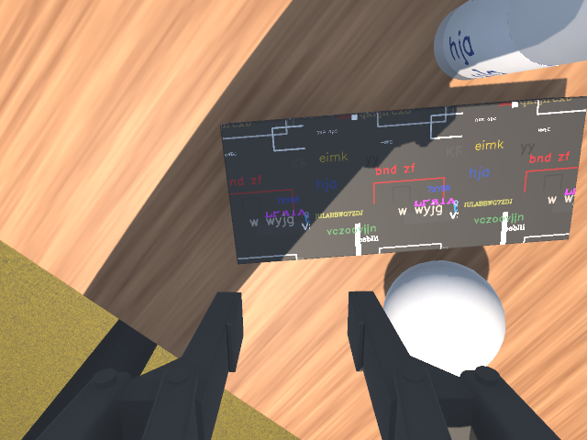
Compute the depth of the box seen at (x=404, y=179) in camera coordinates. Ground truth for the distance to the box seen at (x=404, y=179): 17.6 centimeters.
That's given as 17.6 centimeters.
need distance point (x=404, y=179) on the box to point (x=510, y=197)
Straight line: 5.2 centimeters.
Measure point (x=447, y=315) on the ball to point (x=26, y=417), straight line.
It comes to 141.2 centimeters.
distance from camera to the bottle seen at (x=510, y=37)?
12.5 centimeters from the camera.
